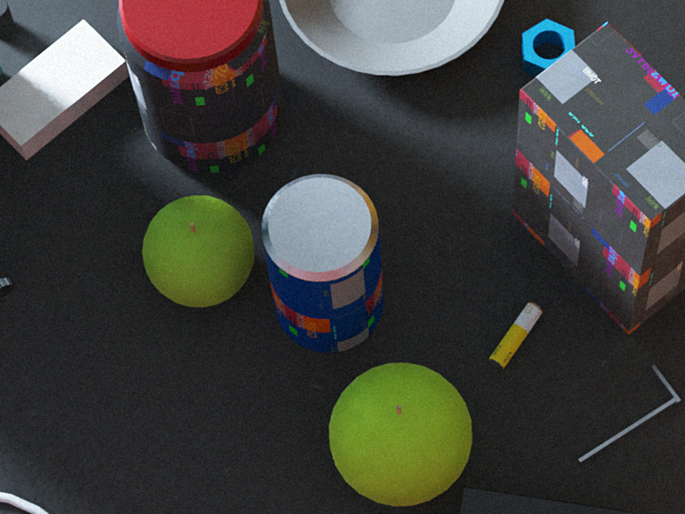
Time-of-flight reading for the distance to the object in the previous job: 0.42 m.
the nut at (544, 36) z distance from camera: 1.5 m
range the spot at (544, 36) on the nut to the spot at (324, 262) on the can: 0.27 m
